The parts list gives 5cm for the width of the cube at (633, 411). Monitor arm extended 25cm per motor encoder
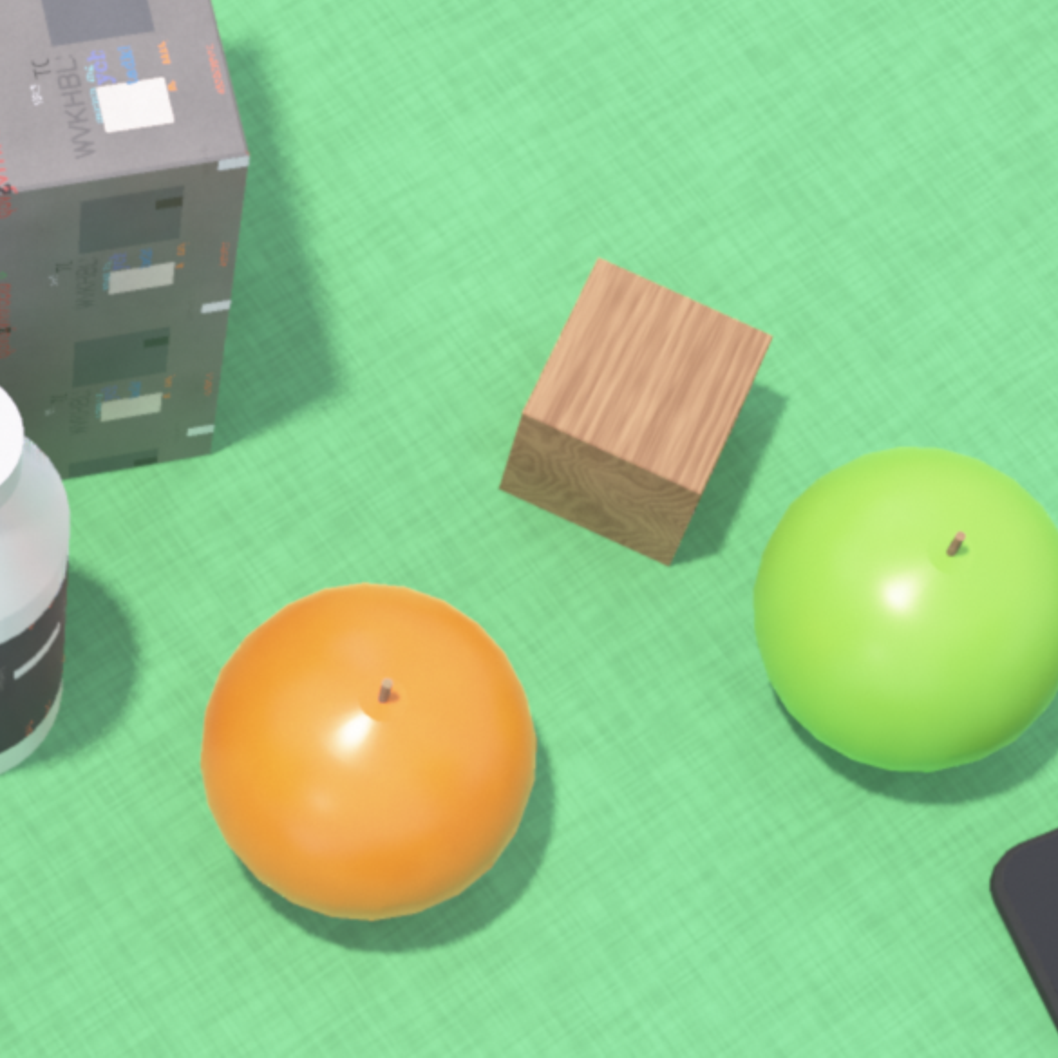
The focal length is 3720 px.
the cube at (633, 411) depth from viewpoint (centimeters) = 96
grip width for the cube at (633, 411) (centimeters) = 5
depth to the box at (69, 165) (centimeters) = 84
